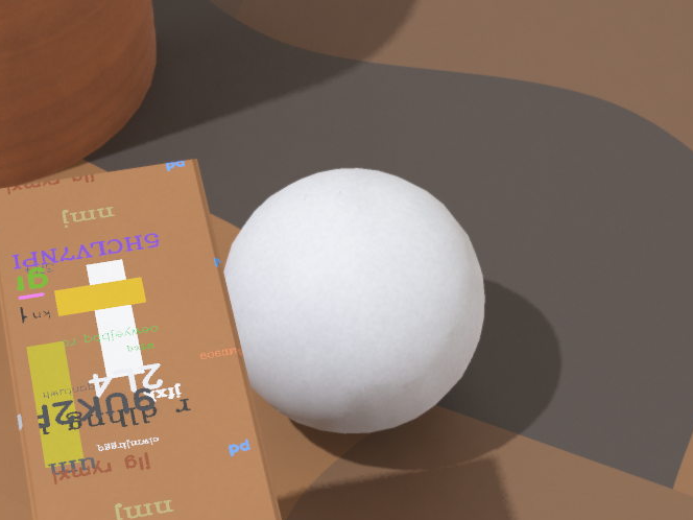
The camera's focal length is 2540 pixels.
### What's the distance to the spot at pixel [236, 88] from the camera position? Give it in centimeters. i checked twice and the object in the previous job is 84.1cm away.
Approximately 47.8cm.

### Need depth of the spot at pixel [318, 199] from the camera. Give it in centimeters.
Roughly 39.8cm.

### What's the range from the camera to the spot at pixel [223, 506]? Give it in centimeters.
30.2cm from the camera.

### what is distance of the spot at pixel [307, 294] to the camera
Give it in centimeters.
Roughly 39.1cm from the viewpoint.

